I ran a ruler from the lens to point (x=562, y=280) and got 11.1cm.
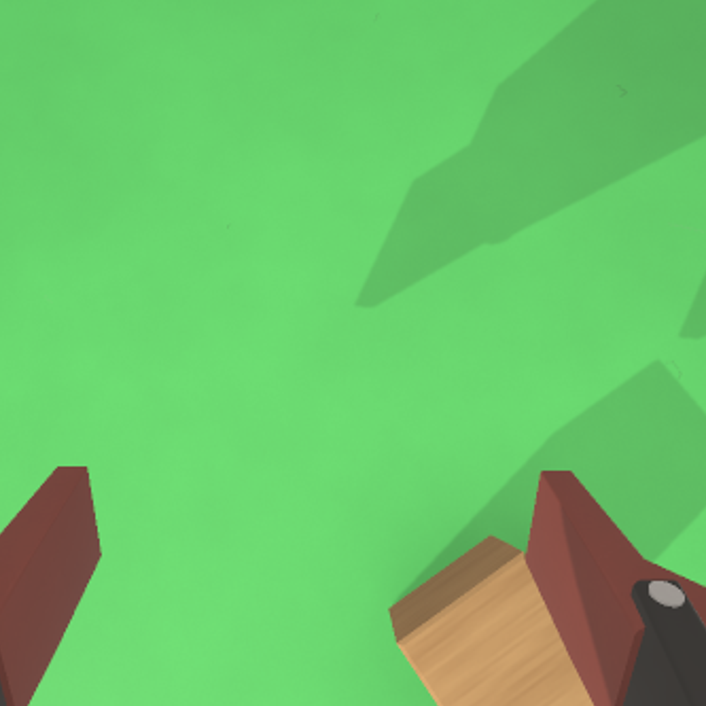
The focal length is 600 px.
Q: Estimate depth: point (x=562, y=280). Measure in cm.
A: 11.1cm.
